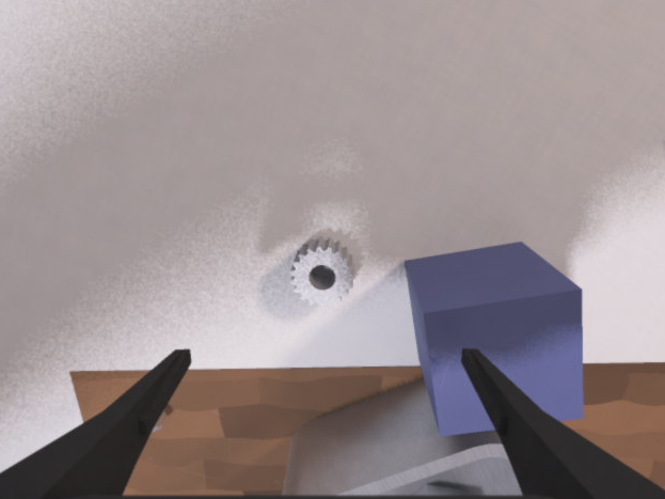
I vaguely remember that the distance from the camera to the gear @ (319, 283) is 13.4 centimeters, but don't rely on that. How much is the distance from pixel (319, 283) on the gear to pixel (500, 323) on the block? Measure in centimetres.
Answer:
approx. 7.6 centimeters
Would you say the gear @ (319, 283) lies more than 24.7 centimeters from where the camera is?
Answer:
no
